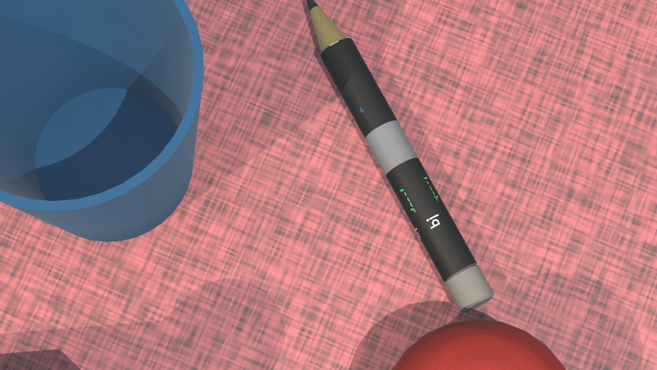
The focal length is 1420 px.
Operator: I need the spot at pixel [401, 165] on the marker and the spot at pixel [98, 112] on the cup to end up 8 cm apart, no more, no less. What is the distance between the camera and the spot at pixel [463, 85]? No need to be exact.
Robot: 52 cm
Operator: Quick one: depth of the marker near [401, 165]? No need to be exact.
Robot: 50 cm
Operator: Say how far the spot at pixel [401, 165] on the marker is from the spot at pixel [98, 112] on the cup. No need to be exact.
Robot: 11 cm
